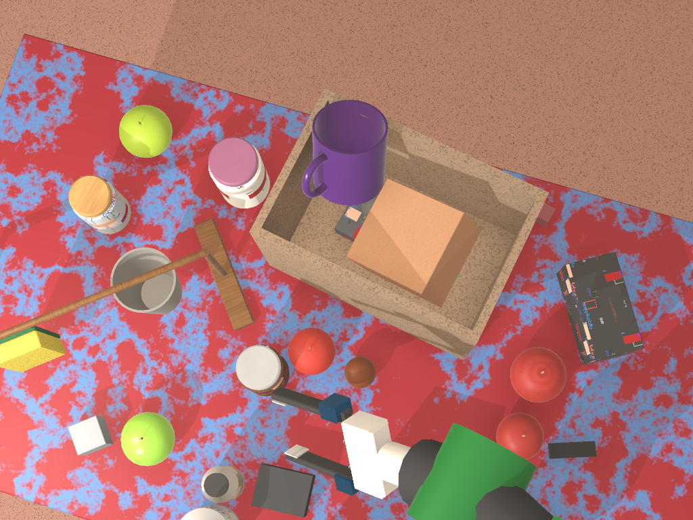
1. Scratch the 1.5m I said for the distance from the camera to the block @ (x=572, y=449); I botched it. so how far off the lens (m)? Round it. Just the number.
1.4
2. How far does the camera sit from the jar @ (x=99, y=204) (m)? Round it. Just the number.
1.4
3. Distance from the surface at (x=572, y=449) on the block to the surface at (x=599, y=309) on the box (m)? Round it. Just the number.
0.2
